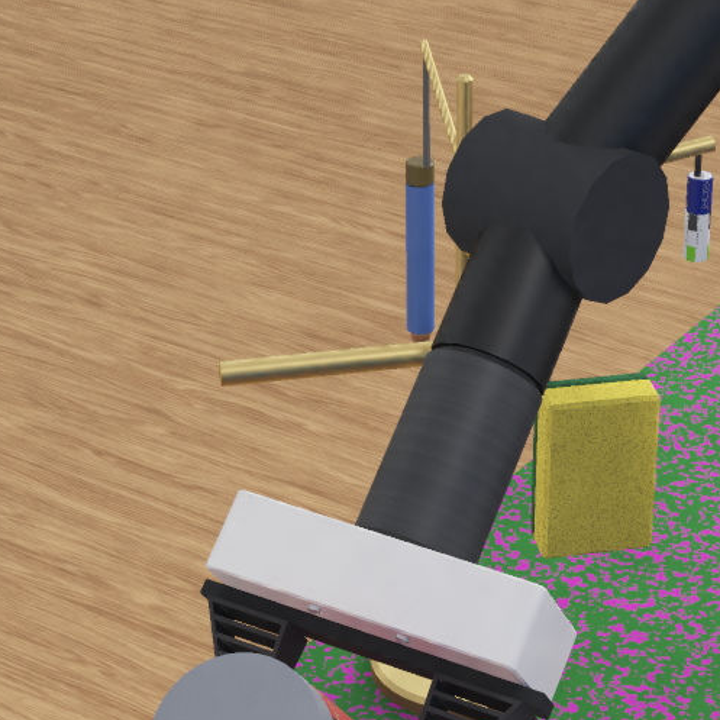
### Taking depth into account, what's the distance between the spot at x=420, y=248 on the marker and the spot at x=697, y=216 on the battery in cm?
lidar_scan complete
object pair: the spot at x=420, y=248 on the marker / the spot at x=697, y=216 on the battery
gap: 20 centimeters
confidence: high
Measured in 3D, the distance from the spot at x=420, y=248 on the marker to the spot at x=697, y=216 on the battery is 20 centimeters.

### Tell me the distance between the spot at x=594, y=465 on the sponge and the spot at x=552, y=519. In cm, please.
As the crow flies, the spot at x=594, y=465 on the sponge to the spot at x=552, y=519 is 3.9 centimeters.

